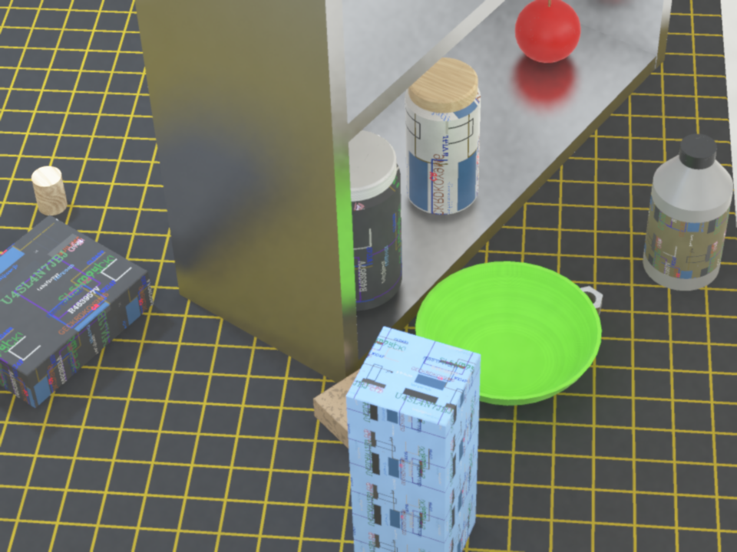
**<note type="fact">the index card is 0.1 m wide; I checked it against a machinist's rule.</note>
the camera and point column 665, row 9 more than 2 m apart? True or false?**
false

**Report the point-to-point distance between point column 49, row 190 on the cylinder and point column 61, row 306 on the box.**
approximately 0.16 m

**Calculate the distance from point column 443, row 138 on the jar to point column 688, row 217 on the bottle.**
approximately 0.22 m

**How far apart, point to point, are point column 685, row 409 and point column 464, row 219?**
approximately 0.27 m

